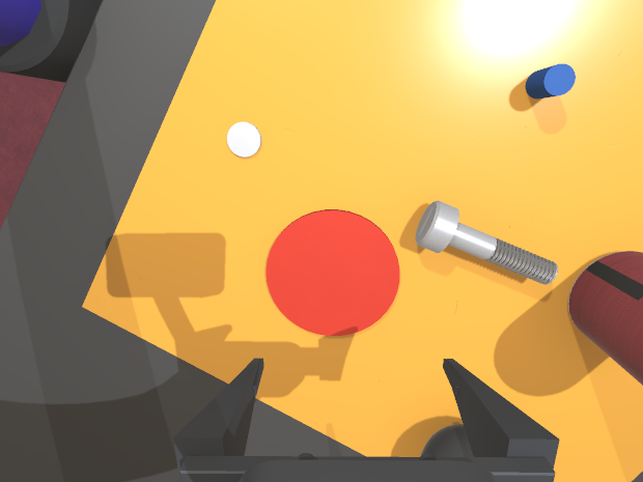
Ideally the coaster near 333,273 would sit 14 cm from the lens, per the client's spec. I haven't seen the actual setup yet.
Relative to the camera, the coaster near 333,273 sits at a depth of 26.6 cm.
